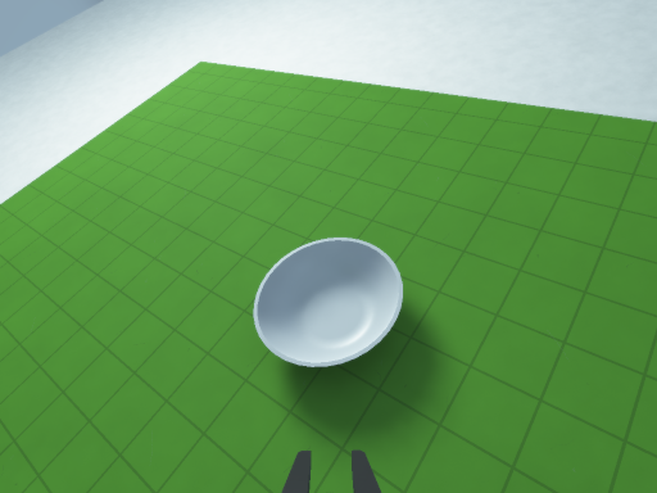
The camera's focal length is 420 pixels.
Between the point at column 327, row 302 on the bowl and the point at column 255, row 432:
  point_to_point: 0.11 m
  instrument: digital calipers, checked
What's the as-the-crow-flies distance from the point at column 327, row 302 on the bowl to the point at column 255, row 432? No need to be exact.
0.11 m
